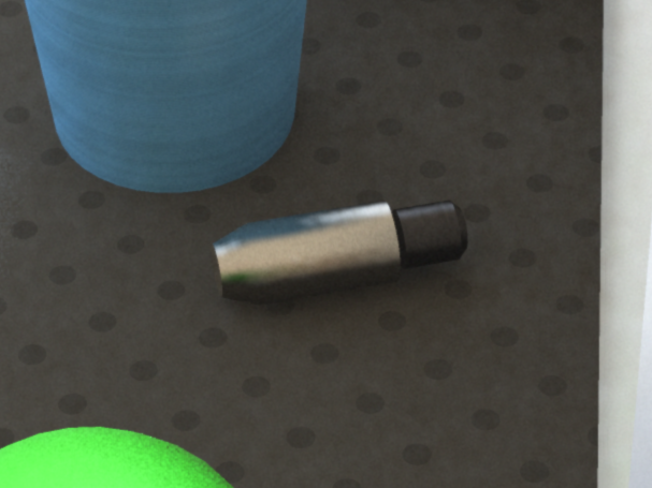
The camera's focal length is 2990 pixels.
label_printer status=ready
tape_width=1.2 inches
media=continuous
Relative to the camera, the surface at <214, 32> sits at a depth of 21.6 inches.
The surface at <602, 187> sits 22.7 inches from the camera.
